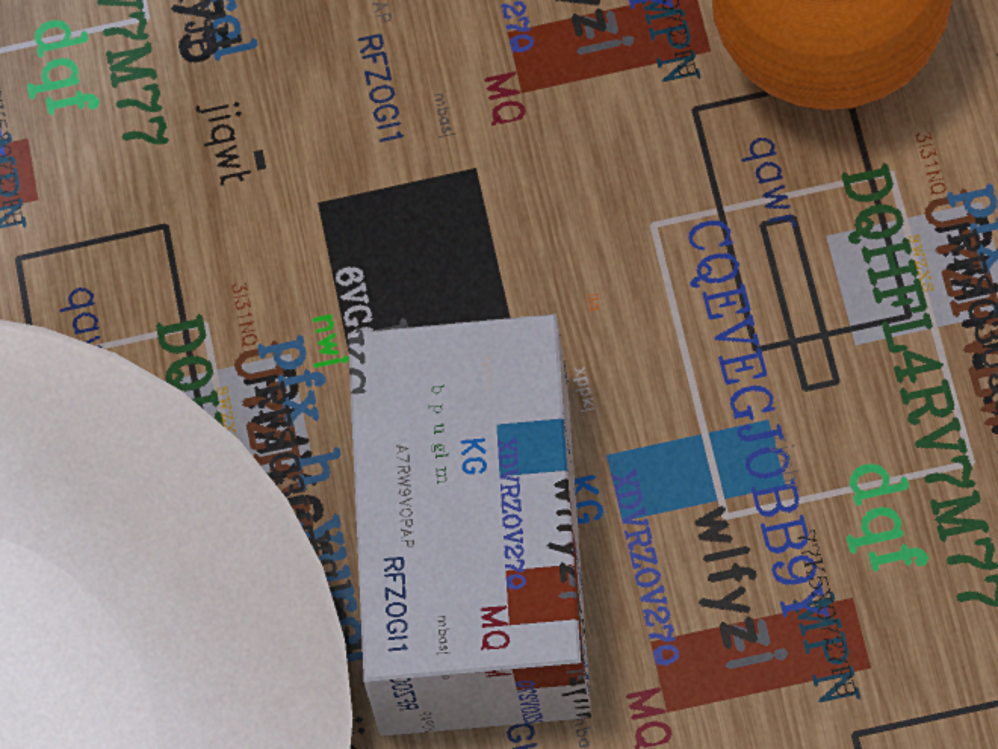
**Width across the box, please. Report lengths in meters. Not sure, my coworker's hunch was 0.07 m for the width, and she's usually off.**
0.06 m.

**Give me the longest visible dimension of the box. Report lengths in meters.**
0.11 m.

